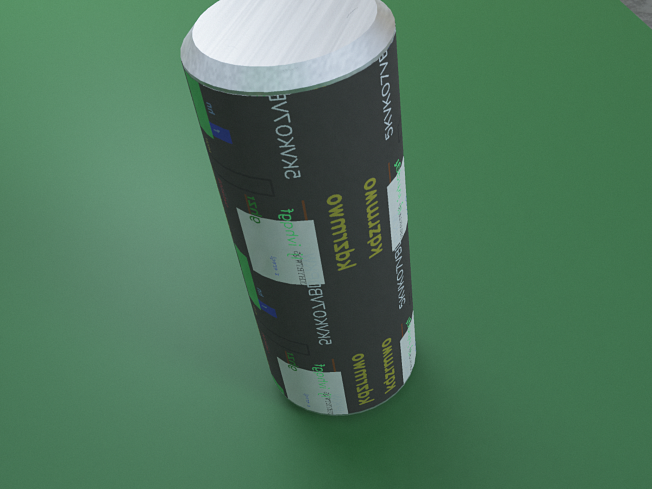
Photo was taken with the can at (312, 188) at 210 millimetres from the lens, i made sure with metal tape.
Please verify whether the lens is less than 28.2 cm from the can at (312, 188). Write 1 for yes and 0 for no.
1
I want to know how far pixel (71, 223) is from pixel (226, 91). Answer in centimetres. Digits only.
24.4
